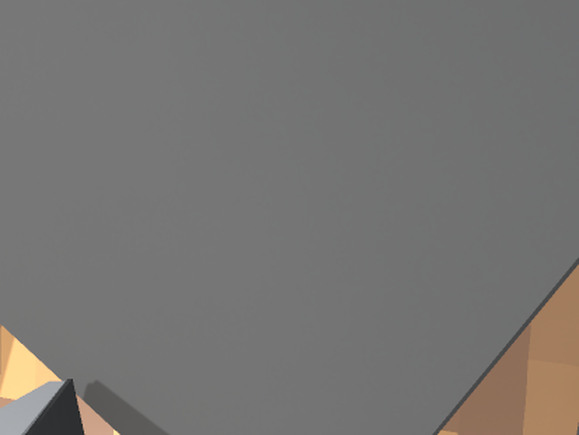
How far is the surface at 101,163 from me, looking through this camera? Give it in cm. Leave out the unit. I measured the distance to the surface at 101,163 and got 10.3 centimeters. 10.3
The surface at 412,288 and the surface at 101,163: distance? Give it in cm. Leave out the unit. 6.6
